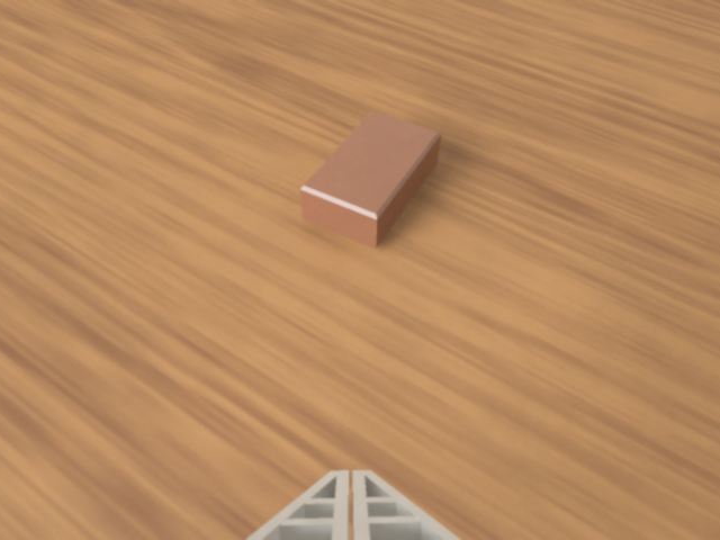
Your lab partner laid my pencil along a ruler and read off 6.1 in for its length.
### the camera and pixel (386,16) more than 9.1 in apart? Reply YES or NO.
YES

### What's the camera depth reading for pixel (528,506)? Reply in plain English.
Pixel (528,506) sits about 7.4 in away.

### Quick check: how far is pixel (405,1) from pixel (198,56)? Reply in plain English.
I get 5.9 in.

